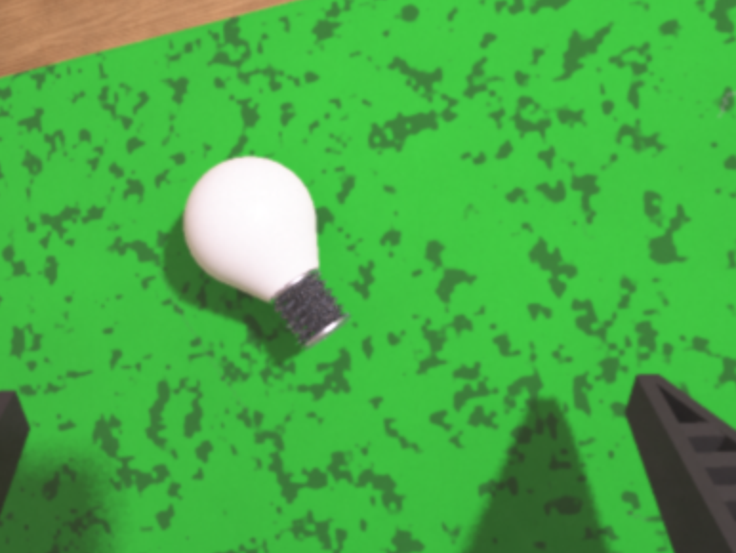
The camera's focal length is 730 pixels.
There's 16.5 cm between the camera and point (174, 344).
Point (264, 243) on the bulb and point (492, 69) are 5.9 cm apart.
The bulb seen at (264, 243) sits 13.5 cm from the camera.
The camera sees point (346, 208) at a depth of 15.5 cm.
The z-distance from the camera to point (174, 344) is 16.5 cm.
